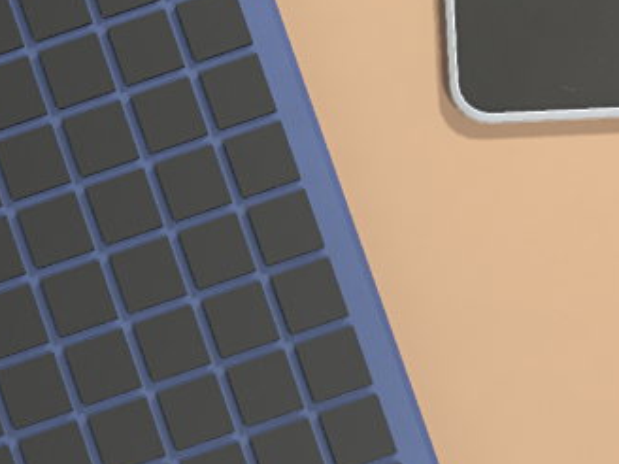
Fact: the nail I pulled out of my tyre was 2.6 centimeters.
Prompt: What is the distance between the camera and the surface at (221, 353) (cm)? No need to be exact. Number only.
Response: 120

